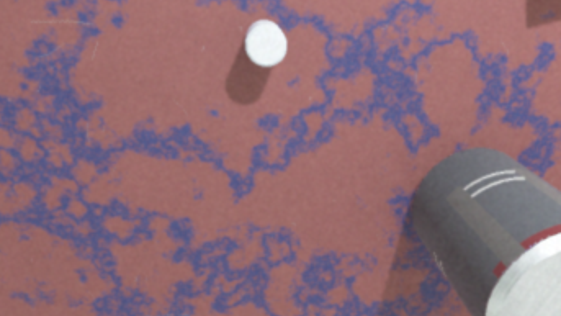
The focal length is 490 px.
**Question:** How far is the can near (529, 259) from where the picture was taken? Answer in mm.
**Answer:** It's 188 mm away.

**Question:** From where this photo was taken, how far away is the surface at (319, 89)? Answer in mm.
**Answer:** It's roughly 269 mm from the lens.

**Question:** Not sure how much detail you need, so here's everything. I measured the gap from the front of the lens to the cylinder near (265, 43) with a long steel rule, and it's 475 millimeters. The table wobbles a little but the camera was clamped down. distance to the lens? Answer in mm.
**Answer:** It's 475 mm, as stated.

